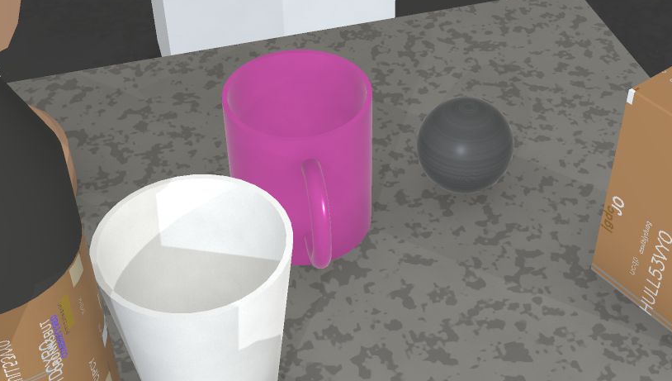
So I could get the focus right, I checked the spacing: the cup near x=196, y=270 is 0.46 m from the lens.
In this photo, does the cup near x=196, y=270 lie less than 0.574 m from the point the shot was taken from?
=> yes
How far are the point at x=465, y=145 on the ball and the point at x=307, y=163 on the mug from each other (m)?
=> Straight line: 0.094 m.
